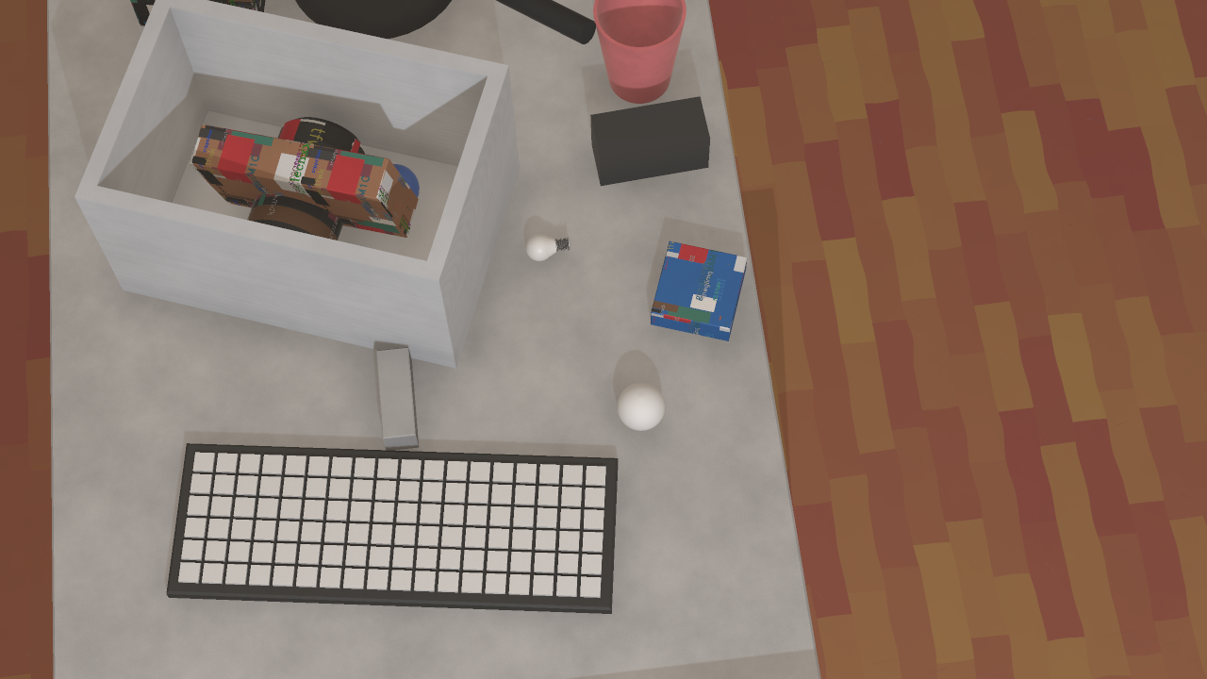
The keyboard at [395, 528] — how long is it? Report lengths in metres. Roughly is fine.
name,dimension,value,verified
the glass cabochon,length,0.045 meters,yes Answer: 0.4 meters
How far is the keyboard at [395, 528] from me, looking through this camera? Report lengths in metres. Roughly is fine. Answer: 1.7 meters
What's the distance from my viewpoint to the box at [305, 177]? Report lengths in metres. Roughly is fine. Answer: 1.7 meters
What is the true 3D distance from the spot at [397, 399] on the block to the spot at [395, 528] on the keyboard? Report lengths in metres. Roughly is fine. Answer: 0.1 meters
